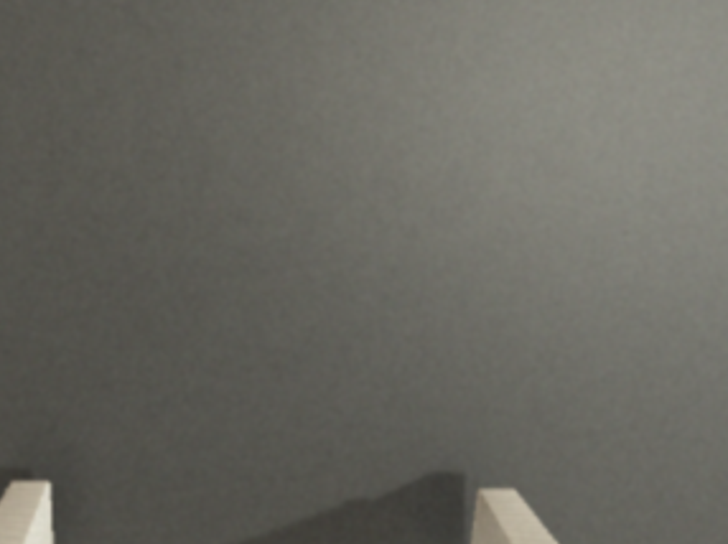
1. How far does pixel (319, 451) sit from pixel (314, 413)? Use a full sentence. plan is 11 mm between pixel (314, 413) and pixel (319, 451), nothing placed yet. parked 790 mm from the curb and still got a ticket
From pixel (314, 413) to pixel (319, 451) it is 8 mm.
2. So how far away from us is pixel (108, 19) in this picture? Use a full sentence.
The z-distance from the camera to pixel (108, 19) is 124 mm.
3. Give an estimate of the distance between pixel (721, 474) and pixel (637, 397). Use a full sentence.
The vector from pixel (721, 474) to pixel (637, 397) has a length of 24 mm.
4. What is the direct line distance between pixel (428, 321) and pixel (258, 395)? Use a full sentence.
Pixel (428, 321) and pixel (258, 395) are 35 mm apart.
